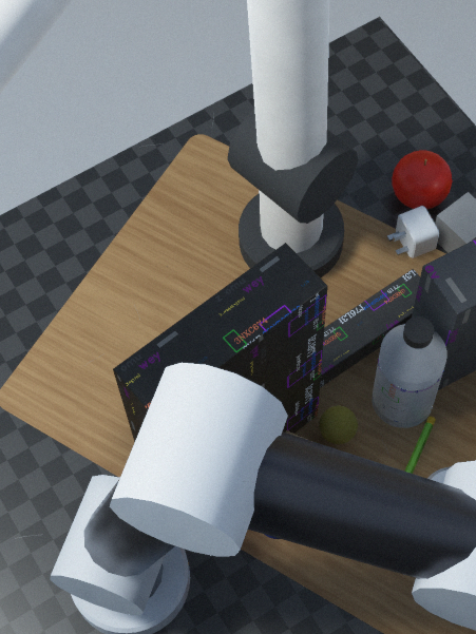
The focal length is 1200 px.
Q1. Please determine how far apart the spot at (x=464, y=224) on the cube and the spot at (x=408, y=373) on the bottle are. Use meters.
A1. 0.259 meters

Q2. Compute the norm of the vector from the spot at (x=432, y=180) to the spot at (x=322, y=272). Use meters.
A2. 0.169 meters

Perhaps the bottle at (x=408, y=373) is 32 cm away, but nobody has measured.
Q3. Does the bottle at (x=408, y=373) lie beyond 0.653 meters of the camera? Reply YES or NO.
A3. YES

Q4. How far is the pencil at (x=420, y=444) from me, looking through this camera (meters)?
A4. 1.328 meters

